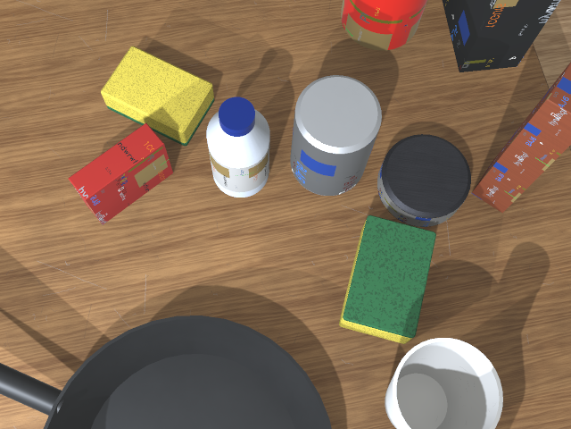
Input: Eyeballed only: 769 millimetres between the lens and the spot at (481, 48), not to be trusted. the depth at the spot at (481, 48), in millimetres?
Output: 700
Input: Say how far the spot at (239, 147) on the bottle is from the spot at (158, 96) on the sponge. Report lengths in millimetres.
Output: 134
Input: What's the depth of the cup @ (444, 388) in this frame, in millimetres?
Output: 629
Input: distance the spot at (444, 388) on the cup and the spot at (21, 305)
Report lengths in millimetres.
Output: 389
